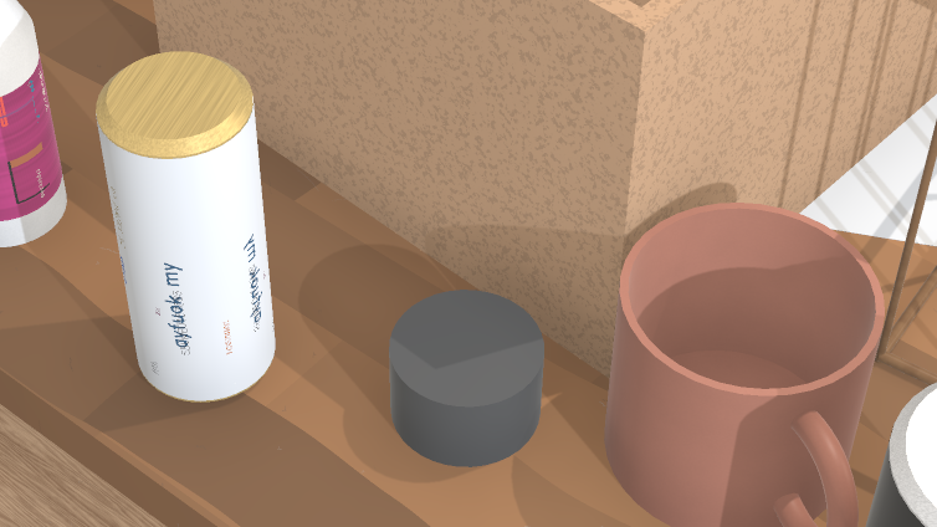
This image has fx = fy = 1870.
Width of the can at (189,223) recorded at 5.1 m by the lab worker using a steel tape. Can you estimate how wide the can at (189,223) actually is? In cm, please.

I think there's been a mix-up: it looks like 5.1 cm, not 5.1 m.

